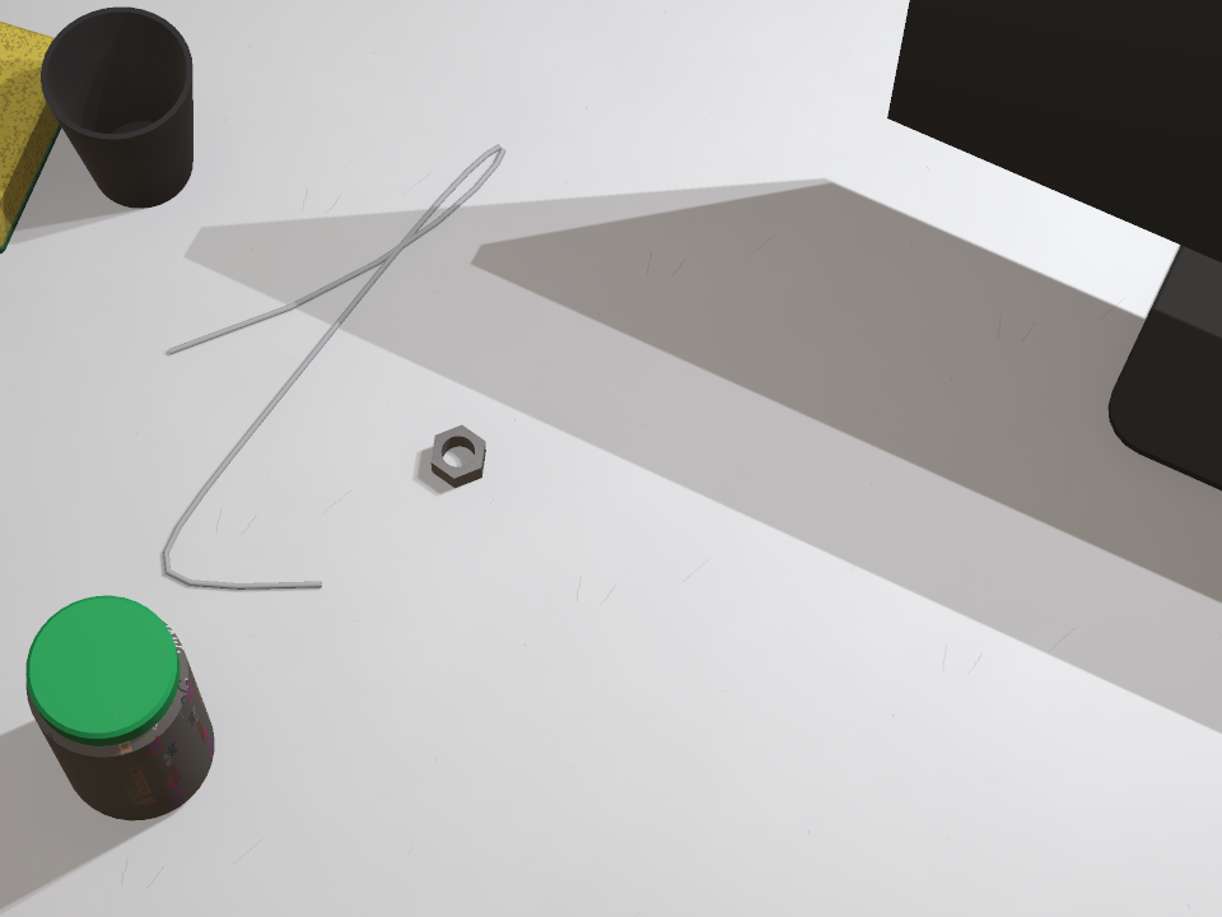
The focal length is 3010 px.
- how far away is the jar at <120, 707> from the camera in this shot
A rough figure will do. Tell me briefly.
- Estimated at 1.3 m.
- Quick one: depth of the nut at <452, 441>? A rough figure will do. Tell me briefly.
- About 1.5 m from the camera.
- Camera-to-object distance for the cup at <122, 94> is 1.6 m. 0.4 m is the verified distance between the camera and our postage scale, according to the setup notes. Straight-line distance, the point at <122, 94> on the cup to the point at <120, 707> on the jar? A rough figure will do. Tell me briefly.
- 0.4 m
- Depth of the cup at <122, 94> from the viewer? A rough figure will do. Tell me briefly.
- According to the information above, 1.6 m.
